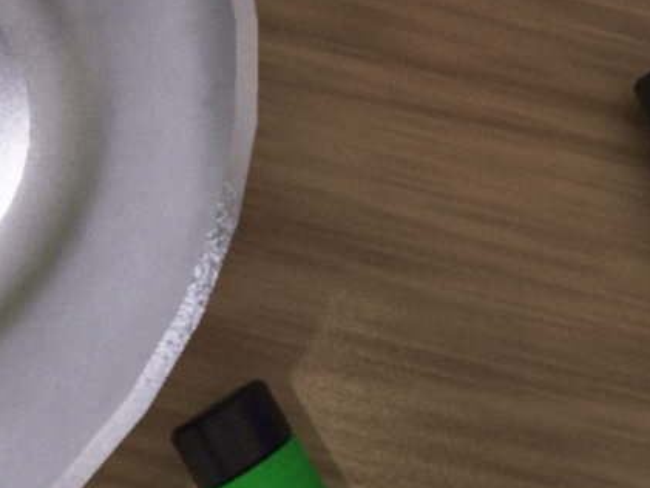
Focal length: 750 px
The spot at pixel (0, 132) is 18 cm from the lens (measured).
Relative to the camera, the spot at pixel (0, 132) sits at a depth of 18 cm.
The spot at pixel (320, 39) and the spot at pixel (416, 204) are 4.8 cm apart.
